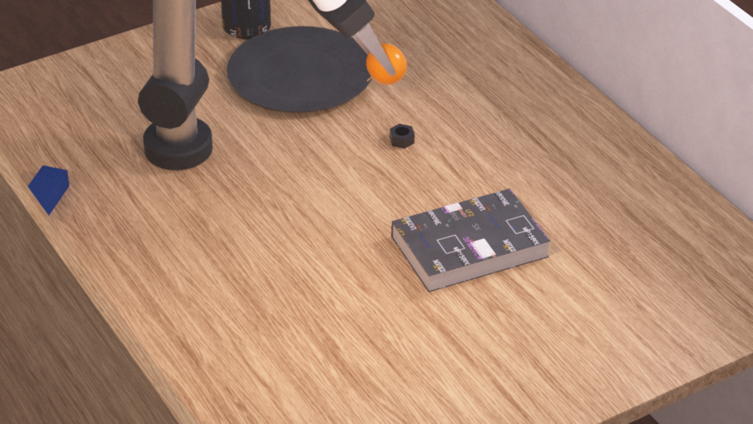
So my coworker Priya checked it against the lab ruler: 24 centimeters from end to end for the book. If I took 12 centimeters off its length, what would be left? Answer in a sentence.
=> That comes to 12 centimeters.
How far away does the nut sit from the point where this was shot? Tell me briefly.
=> 354 centimeters.
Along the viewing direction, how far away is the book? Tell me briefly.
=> 329 centimeters from the camera.
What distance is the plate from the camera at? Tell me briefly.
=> 374 centimeters from the camera.
